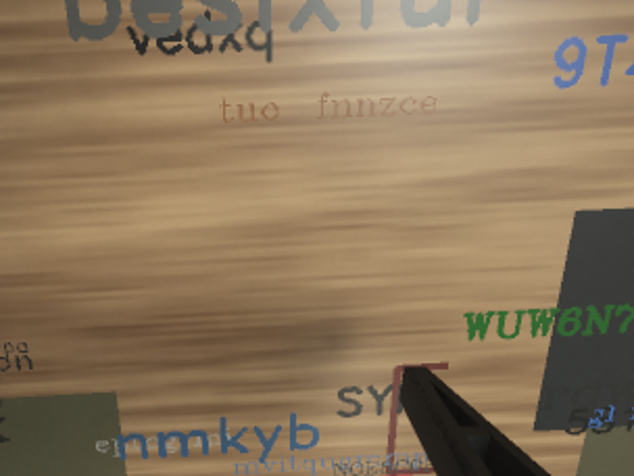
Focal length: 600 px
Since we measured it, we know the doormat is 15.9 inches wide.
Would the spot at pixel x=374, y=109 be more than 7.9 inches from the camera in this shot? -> no
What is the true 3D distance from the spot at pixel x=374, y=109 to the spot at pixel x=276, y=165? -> about 1.1 inches
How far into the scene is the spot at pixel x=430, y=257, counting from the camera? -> about 6.5 inches
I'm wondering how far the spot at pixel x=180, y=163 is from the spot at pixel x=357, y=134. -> about 1.7 inches
